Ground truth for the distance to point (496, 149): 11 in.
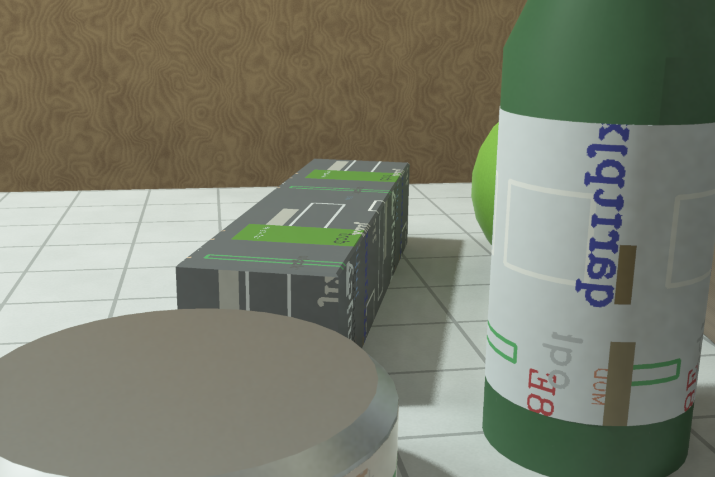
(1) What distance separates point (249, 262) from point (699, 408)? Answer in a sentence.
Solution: I get 4 in.
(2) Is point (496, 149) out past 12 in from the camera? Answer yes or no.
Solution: No
